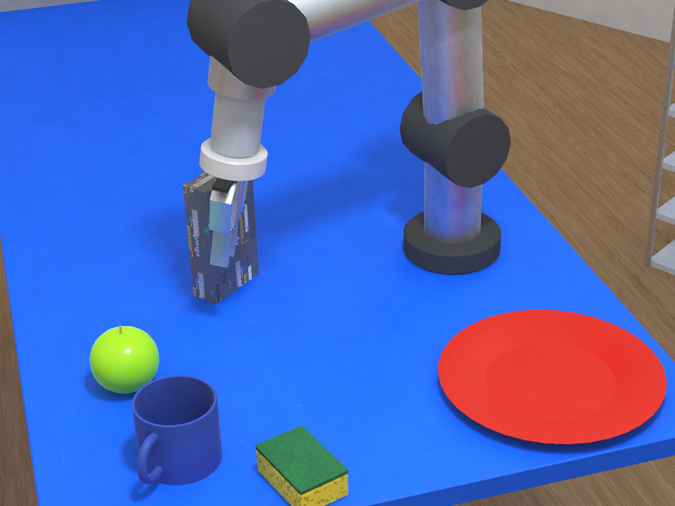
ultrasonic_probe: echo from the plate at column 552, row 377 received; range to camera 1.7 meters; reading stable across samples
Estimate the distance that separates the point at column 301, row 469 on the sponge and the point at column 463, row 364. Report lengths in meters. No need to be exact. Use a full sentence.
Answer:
A string stretched from the point at column 301, row 469 on the sponge to the point at column 463, row 364 would measure 0.3 meters.
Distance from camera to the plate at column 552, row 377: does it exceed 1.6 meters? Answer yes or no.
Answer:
yes
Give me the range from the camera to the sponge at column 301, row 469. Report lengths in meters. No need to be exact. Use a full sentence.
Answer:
The range from the camera to the sponge at column 301, row 469 is 1.5 meters.
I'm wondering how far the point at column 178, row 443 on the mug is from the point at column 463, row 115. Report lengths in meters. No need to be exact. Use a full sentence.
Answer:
In the real scene, the point at column 178, row 443 on the mug and the point at column 463, row 115 are separated by 0.6 meters, point to point.
